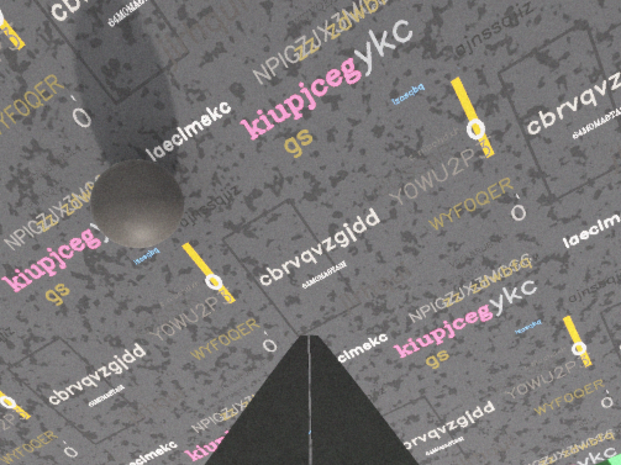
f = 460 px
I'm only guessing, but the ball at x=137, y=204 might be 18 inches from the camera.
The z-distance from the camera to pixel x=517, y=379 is 12 inches.
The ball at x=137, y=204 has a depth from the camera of 8 inches.
